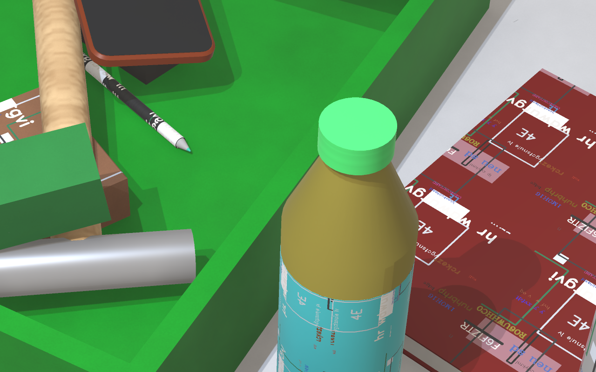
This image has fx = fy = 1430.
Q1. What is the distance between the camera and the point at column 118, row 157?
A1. Approximately 77.8 cm.

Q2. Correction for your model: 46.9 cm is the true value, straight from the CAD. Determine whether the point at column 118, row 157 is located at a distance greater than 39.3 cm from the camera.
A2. Yes.

